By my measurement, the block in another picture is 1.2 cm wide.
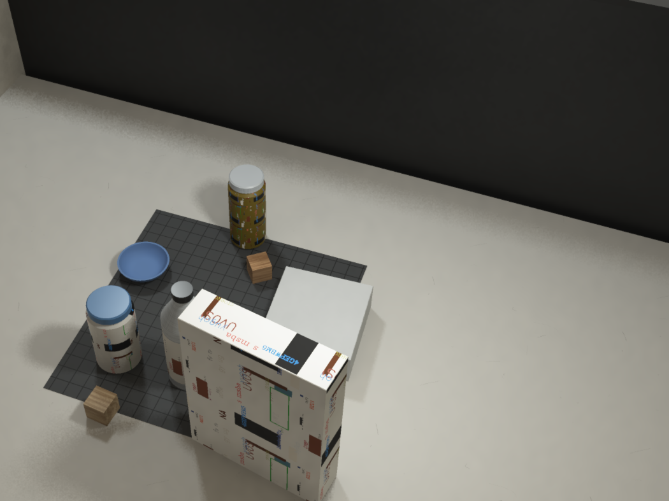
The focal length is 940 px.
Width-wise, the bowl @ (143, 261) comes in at 9 cm.
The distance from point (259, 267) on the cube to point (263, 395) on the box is 40 cm.
